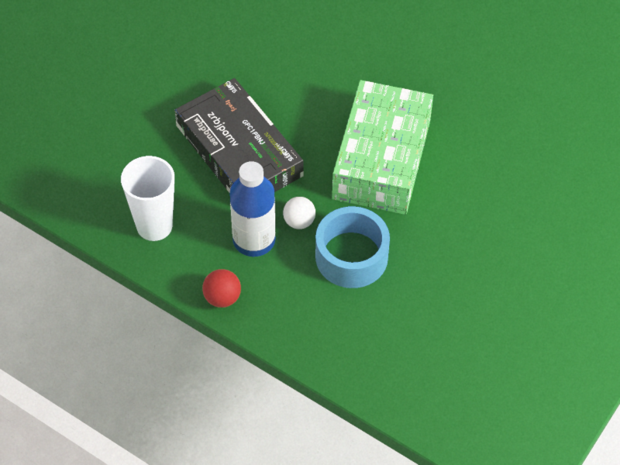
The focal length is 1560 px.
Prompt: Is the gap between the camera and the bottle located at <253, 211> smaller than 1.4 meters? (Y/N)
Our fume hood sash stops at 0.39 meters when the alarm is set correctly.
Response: N

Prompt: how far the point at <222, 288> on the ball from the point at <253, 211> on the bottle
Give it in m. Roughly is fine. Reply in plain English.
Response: The direct distance between the point at <222, 288> on the ball and the point at <253, 211> on the bottle works out to 0.1 meters.

